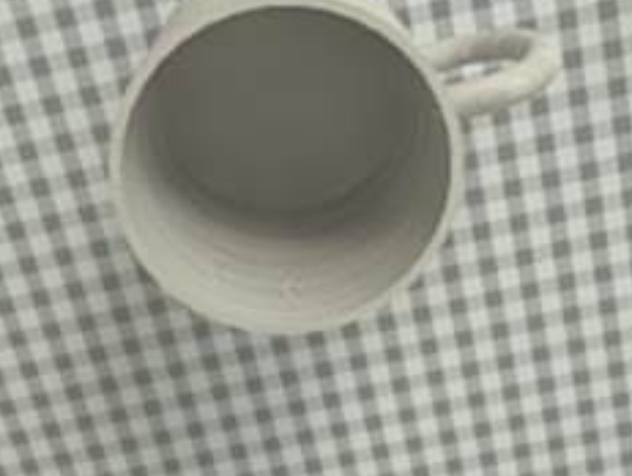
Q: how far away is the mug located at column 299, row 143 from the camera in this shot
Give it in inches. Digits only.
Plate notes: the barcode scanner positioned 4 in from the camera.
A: 14.5
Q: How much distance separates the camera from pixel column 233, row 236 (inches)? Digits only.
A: 13.4
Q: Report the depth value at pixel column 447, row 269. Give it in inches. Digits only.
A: 15.4
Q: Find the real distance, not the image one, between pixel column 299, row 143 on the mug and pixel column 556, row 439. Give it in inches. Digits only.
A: 6.3
